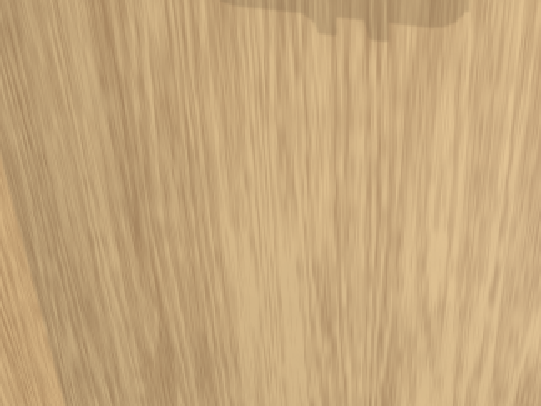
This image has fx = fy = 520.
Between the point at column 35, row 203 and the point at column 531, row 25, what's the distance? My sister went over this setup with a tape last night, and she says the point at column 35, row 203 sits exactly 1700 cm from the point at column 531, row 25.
About 30.5 cm, going by the photo. Is 1700 cm a typo?
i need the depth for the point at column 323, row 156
26.4 cm
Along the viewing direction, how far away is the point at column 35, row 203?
35.8 cm
